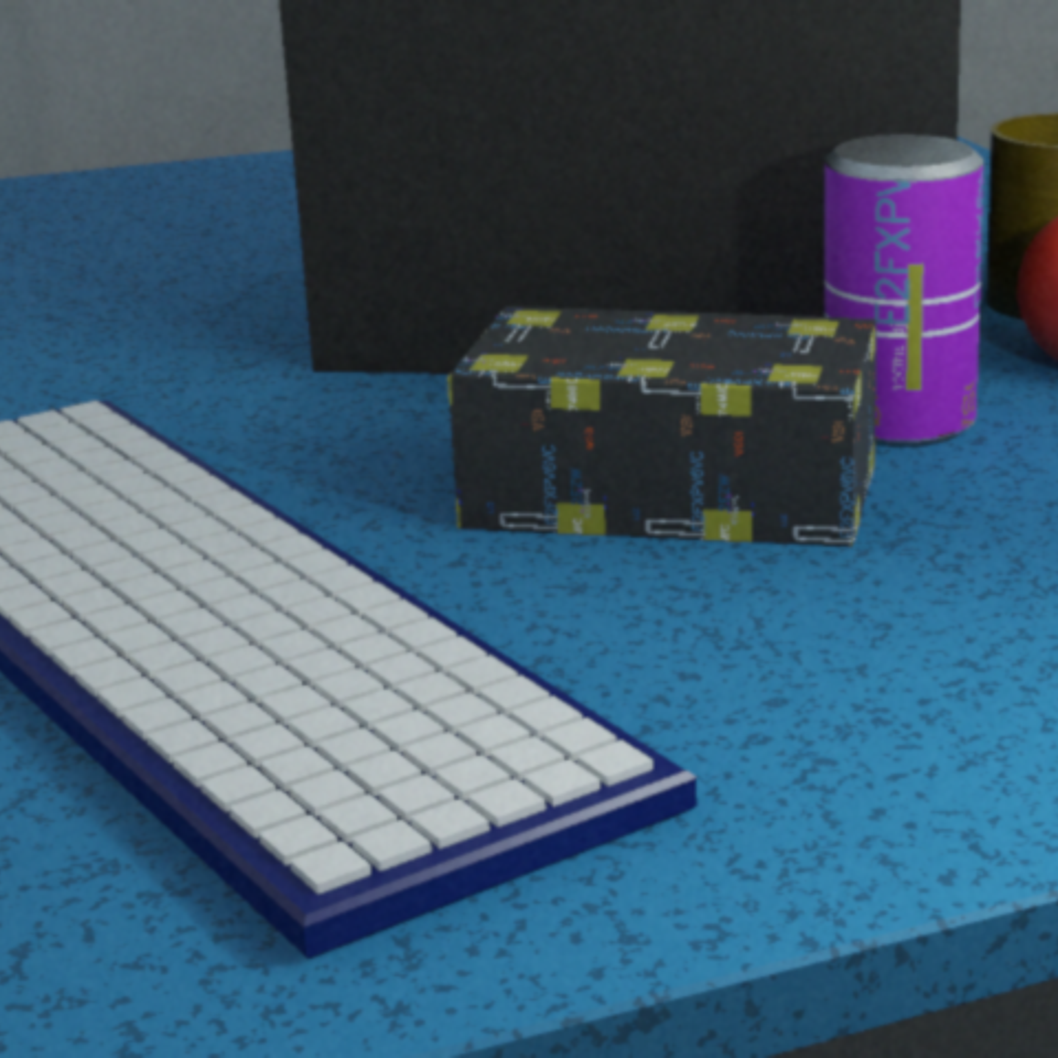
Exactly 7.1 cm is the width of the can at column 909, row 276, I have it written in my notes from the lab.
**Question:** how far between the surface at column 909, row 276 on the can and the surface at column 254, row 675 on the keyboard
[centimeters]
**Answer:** 37.4 cm

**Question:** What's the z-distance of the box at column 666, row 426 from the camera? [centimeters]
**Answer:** 95.7 cm

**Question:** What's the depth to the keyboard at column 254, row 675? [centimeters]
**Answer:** 81.6 cm

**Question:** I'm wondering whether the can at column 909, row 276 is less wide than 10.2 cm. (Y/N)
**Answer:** Y

